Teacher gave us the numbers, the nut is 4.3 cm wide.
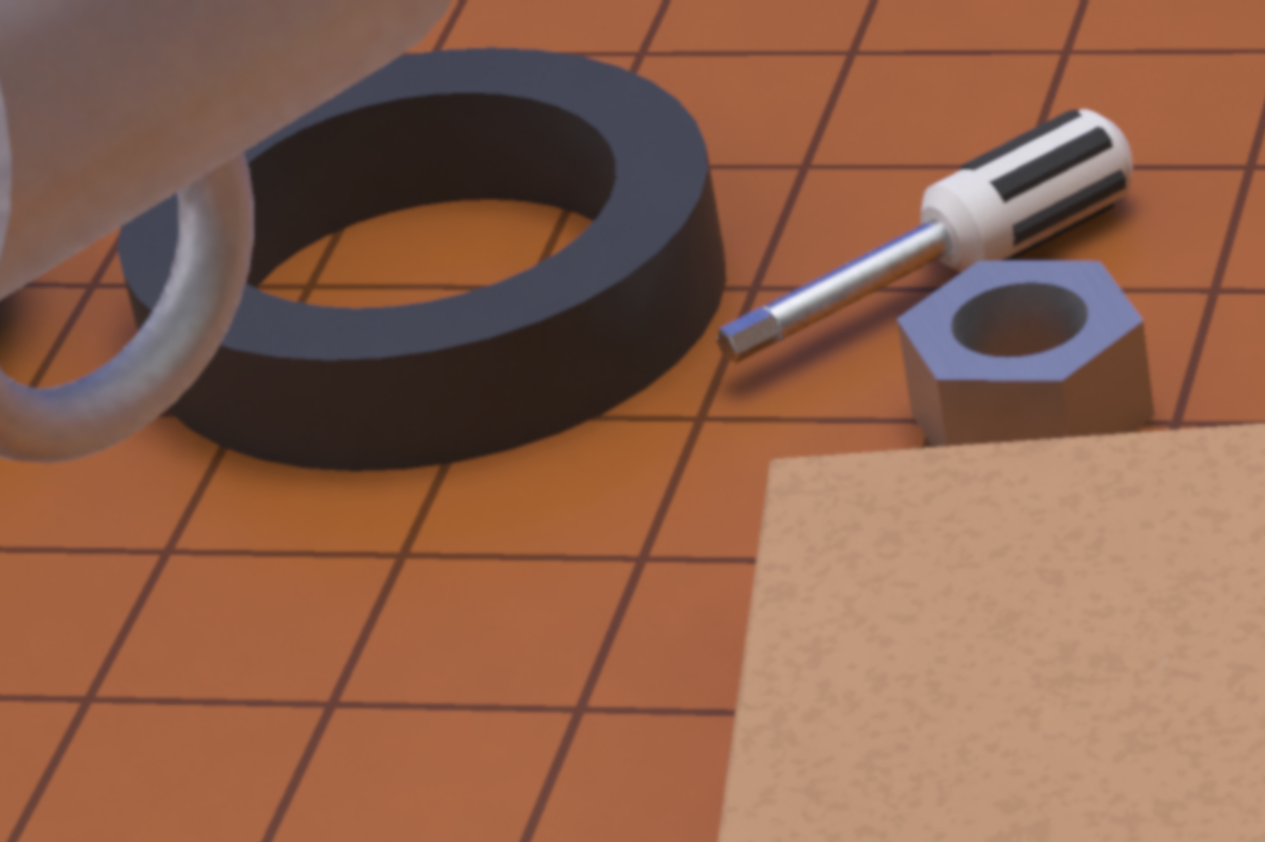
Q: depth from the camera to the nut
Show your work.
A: Physical span ~ 4.3 cm (from the question)
Edges: (903, 358), (1145, 340)
Apparent span = sqrt((1145 - 903)**2 + (358 - 340)**2) = 243 px
Focal length ~ 5320 px
Distance = focal length * physical span / apparent span = 5320 * 4.3 / 243 = 94.1 cm
